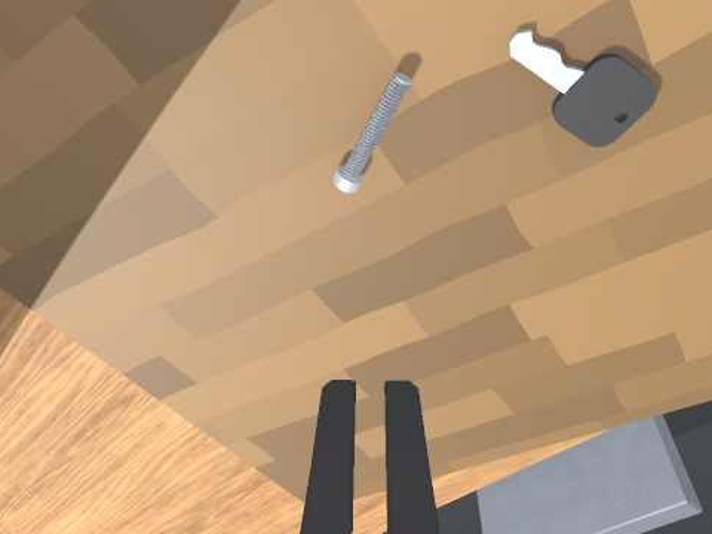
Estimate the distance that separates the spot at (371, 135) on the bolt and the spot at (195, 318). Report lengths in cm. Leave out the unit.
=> 12.1
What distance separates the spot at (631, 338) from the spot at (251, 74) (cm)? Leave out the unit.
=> 19.5
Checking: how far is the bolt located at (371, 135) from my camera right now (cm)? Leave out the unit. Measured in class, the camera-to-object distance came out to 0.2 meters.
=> 20
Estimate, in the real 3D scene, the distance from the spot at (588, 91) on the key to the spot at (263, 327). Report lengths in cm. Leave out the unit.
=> 16.7
